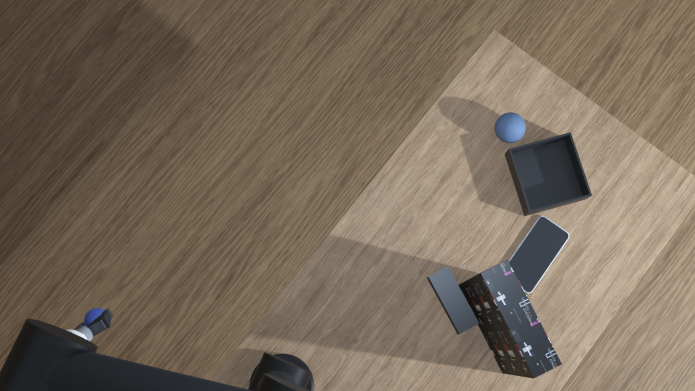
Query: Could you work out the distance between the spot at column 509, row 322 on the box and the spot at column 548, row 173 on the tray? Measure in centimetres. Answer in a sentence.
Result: A string stretched from the spot at column 509, row 322 on the box to the spot at column 548, row 173 on the tray would measure 46 centimeters.
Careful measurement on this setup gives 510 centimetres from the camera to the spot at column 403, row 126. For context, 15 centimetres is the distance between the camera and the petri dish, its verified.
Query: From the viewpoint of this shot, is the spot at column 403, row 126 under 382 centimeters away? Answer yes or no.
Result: no
